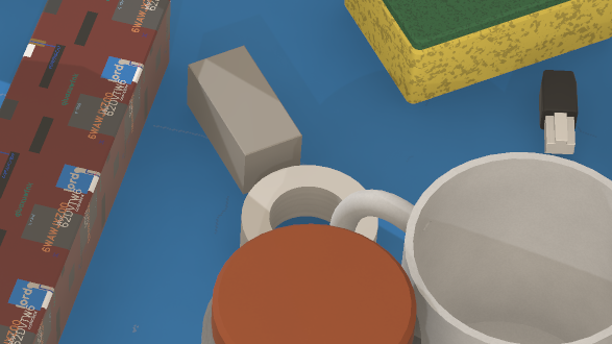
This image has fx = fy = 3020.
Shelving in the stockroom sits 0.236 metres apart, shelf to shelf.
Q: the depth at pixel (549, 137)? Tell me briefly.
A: The camera is separated from pixel (549, 137) by 1.228 metres.
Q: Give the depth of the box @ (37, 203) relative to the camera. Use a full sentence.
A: The distance between the lens and the box @ (37, 203) is 1.154 metres.
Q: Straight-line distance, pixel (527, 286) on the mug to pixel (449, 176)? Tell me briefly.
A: Pixel (527, 286) on the mug and pixel (449, 176) are 0.084 metres apart.
